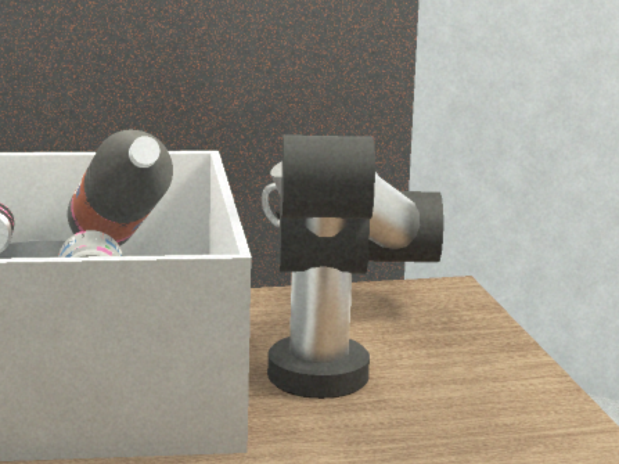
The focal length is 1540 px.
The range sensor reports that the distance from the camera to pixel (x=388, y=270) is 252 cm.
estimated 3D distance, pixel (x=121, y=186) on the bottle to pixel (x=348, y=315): 32 cm
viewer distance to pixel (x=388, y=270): 252 cm
